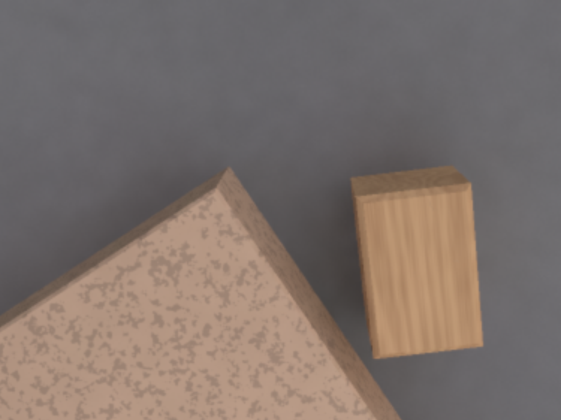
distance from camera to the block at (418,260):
18.6 cm
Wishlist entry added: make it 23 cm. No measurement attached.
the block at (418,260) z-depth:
18.6 cm
